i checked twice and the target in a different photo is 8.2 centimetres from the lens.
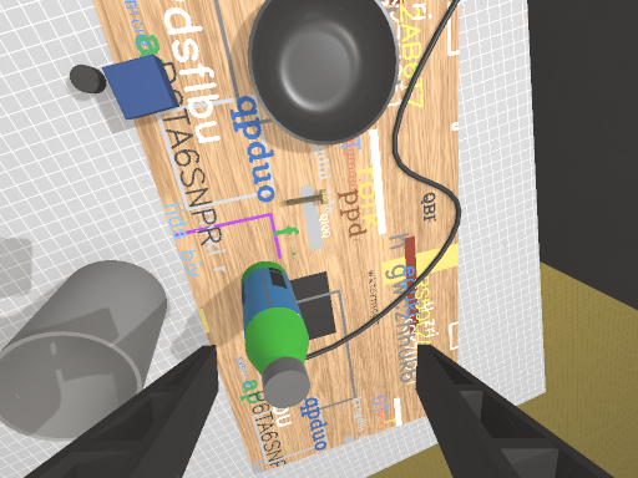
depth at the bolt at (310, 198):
32.7 centimetres
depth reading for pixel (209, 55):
27.6 centimetres
